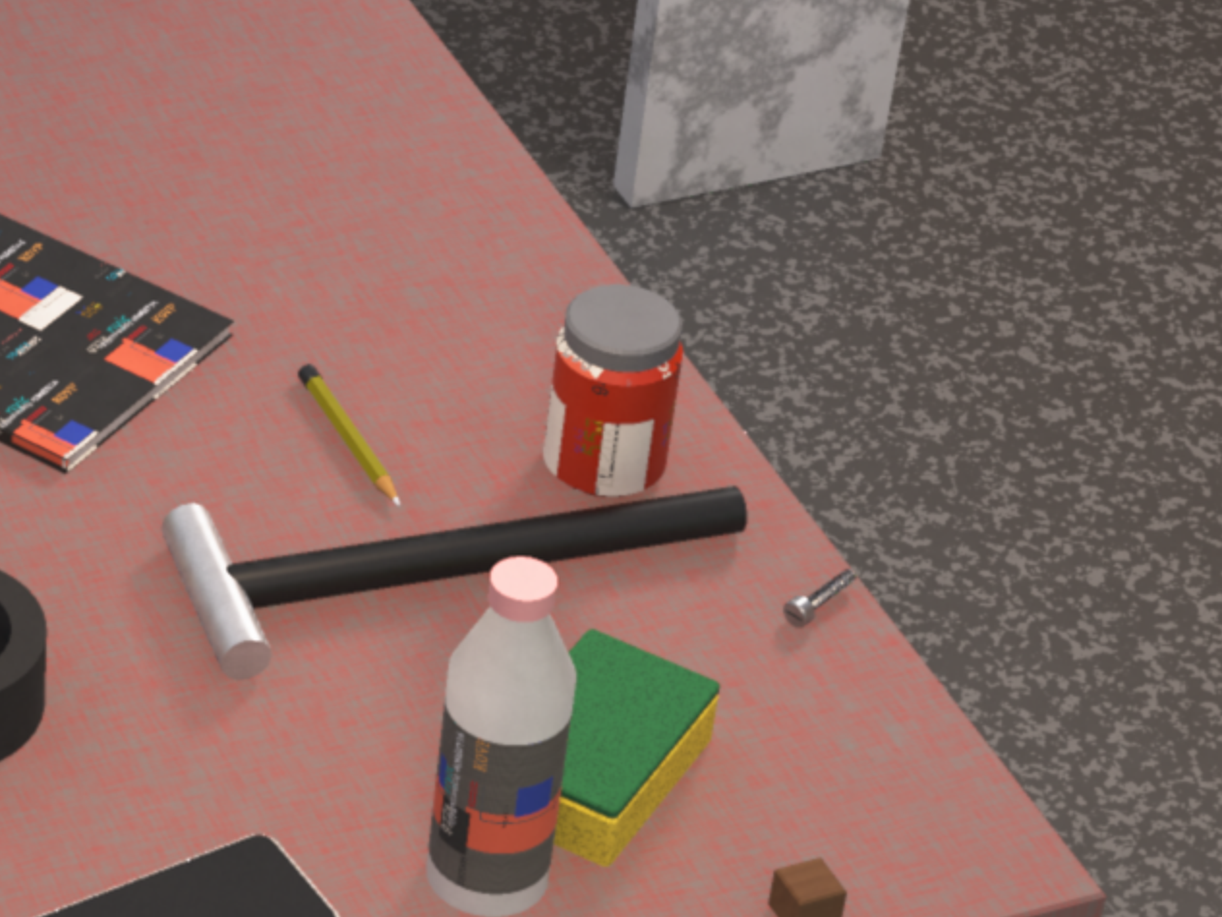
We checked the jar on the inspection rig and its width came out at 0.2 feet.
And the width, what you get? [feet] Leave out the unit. 0.2
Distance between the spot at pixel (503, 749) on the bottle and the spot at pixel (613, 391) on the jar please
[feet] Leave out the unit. 1
